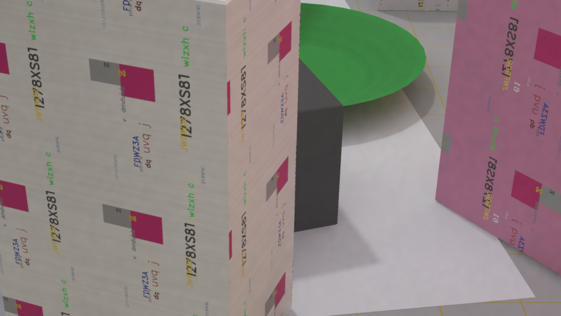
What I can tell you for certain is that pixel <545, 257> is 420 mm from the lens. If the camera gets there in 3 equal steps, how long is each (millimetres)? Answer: 140
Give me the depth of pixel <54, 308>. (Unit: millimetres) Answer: 348
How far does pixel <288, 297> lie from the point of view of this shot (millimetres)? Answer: 384
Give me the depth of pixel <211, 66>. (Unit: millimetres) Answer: 272
